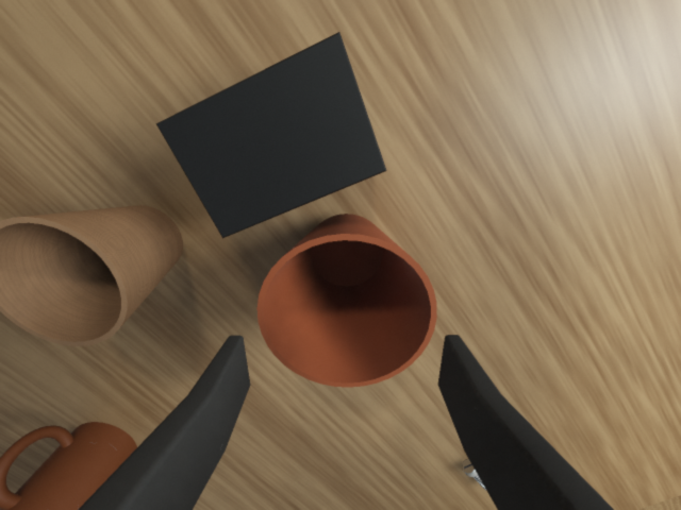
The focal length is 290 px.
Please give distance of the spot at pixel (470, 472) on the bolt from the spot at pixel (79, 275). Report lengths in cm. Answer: 38.9 cm
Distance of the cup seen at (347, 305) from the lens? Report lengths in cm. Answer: Somewhere near 21.5 cm.
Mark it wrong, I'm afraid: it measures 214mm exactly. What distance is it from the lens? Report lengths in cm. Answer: From what you told me, 21.4 cm.
